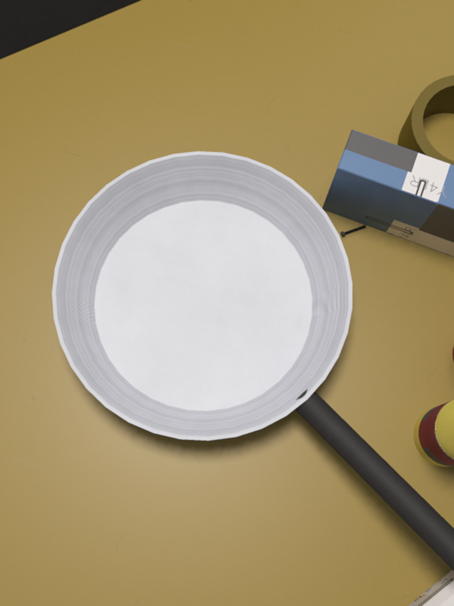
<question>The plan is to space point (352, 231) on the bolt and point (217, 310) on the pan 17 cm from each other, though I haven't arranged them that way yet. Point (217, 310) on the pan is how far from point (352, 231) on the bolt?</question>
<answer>14 cm.</answer>
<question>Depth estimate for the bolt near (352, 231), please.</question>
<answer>62.6 cm.</answer>
